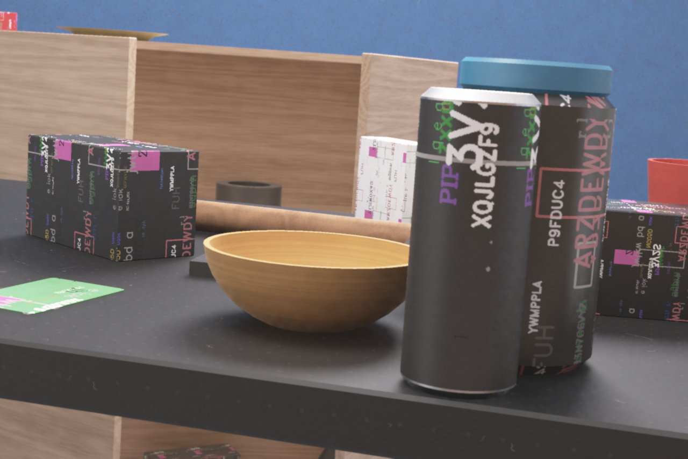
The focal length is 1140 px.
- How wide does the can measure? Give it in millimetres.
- 52 mm
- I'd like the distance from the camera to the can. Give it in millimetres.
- 484 mm
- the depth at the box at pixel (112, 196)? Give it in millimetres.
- 769 mm
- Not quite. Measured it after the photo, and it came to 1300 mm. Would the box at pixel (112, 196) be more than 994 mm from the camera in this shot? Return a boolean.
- true
